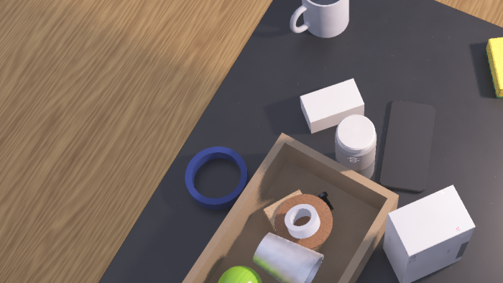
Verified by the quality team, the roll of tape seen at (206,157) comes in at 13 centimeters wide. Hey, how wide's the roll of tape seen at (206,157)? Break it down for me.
True size ~ 13.0 cm (as stated)
No estimate is needed, so the answer is 13.0 cm.
